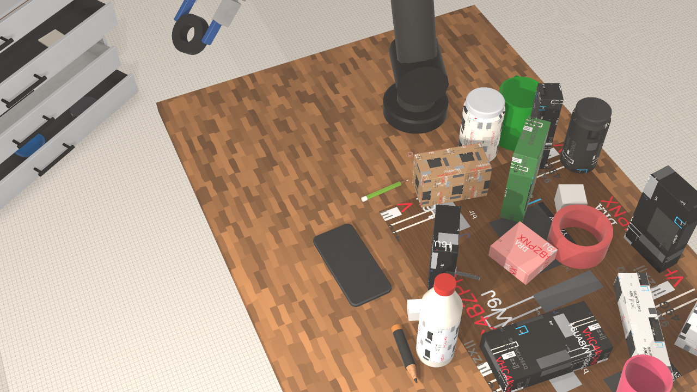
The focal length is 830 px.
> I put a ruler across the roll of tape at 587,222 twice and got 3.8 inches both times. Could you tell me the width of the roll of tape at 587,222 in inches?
3.8 inches
